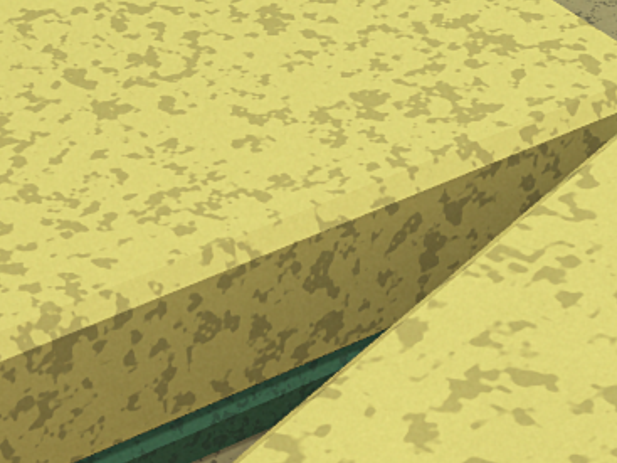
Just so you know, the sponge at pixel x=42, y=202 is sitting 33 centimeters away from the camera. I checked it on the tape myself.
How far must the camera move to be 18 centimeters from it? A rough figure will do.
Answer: 15 centimeters.
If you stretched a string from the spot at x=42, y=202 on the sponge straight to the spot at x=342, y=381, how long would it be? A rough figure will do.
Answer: About 5 centimeters.
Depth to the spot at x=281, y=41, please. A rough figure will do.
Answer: About 36 centimeters.
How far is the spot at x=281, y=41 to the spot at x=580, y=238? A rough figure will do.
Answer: About 5 centimeters.
